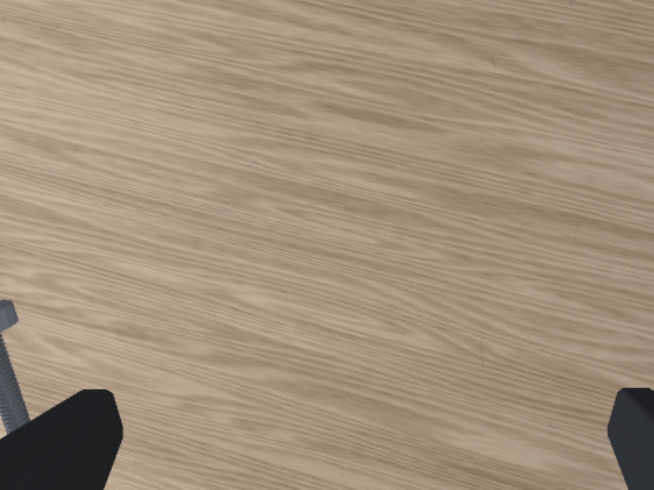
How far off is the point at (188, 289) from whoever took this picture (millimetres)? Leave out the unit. 261
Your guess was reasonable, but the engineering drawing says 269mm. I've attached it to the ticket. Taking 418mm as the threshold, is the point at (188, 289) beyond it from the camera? No
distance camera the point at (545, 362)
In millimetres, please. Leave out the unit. 237
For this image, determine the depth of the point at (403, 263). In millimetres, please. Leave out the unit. 240
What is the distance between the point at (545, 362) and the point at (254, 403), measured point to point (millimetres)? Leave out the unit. 145
